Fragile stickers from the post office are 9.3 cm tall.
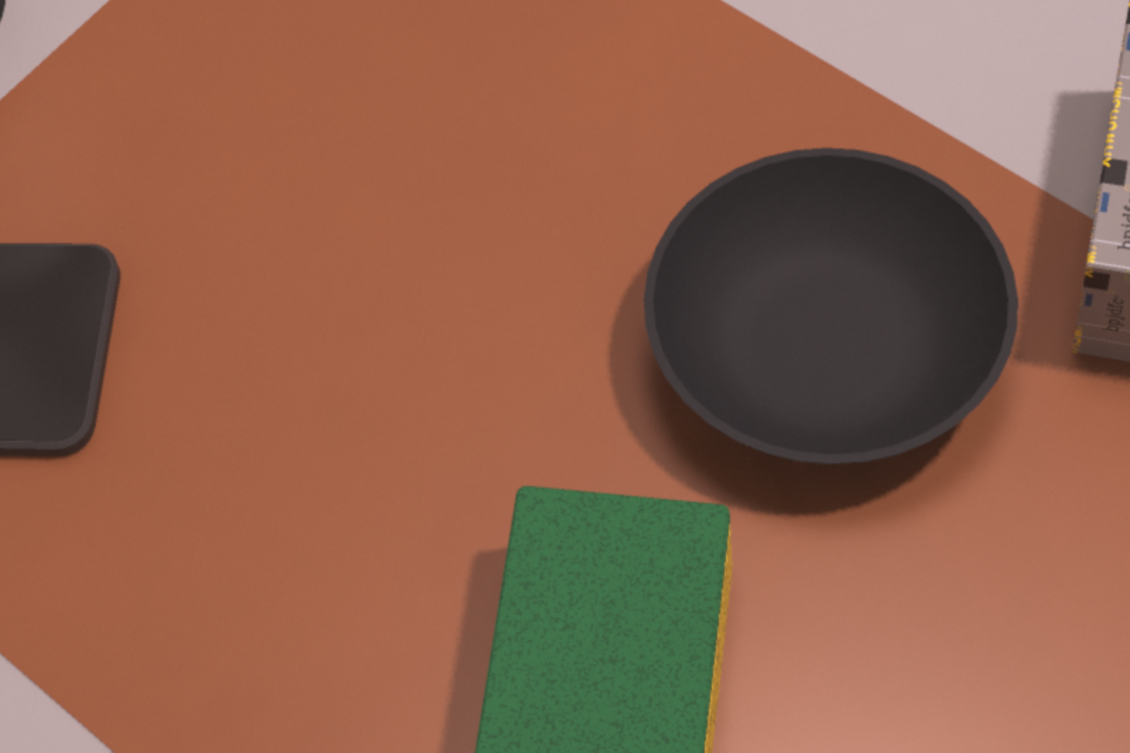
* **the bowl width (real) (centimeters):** 11.2
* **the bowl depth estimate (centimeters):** 83.8
